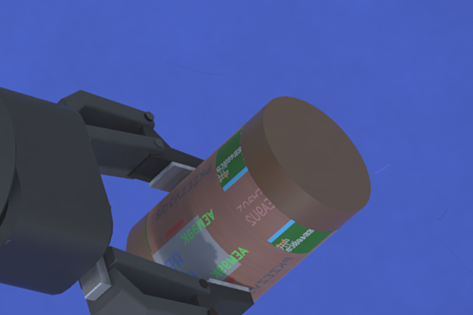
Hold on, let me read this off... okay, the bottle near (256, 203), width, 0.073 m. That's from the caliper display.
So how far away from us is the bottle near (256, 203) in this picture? About 1.489 m.
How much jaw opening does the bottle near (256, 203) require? 0.073 m.
